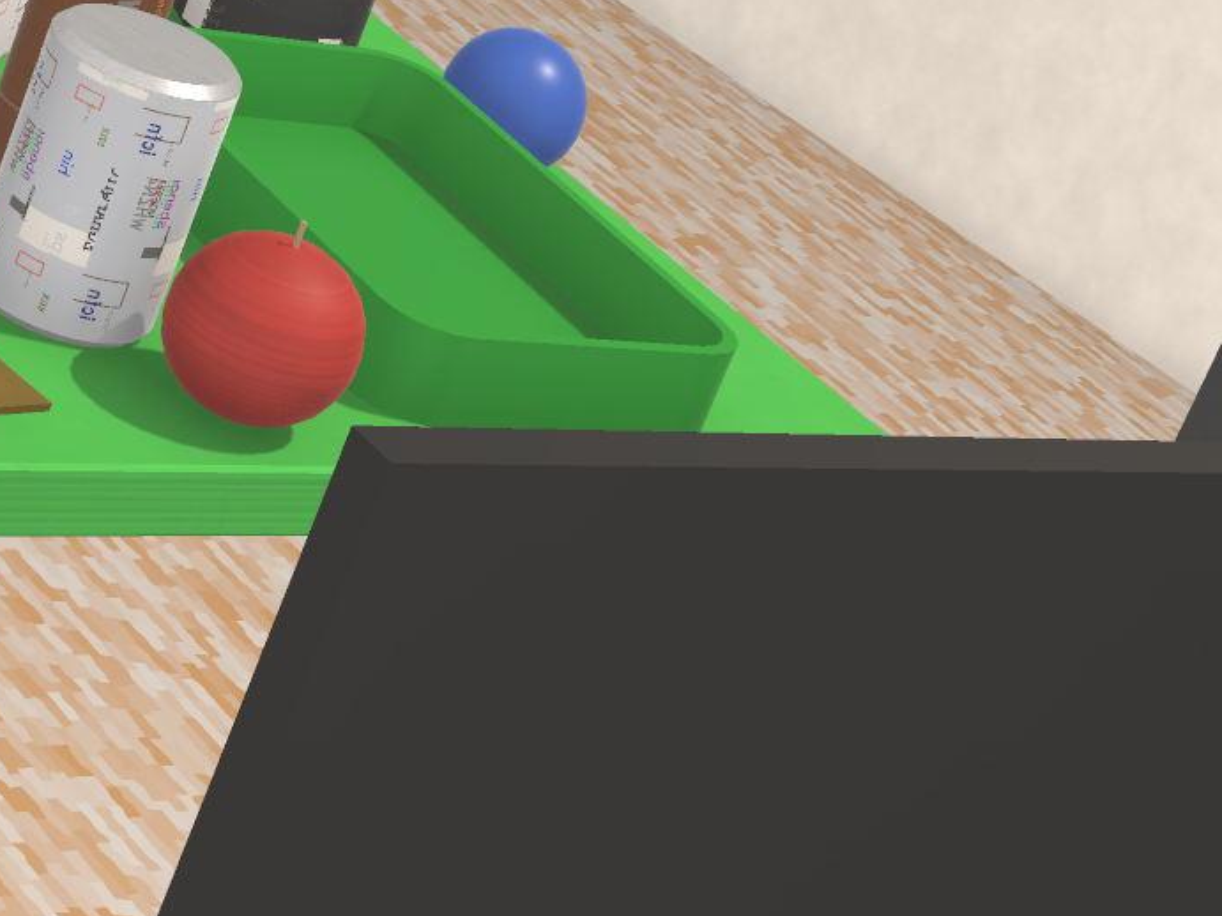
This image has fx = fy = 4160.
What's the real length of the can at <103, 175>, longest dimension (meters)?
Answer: 0.13 m
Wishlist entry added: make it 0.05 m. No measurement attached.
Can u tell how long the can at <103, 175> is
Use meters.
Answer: 0.13 m
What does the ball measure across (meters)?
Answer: 0.06 m
